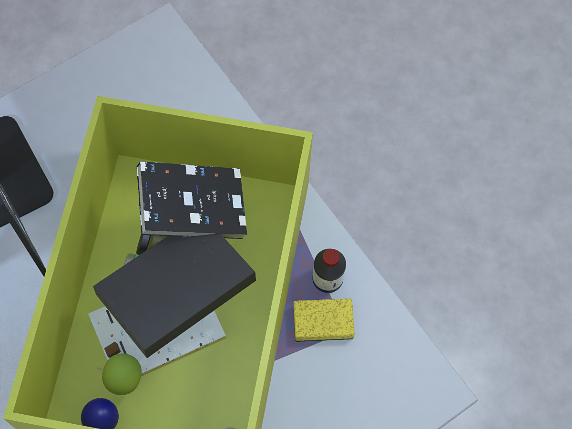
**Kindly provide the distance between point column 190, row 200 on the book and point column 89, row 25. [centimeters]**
~135 cm

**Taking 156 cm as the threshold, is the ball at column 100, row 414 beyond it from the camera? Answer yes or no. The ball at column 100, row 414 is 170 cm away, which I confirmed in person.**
yes

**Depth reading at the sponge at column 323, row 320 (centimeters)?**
~181 cm

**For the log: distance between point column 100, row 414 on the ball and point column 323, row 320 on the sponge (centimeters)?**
~42 cm

